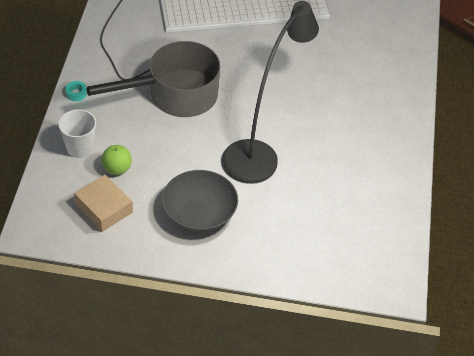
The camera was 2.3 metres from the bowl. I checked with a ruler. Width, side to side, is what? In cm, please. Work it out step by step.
Depth = 230.0 cm (given)
Edge pixels: (162, 200), (238, 200)
Span in the image = 238 - 162 = 76 px
Focal length ≈ 1060 px
Actual span = depth · span in the image / focal length = 230.0 · 76 / 1060 = 16.5 cm
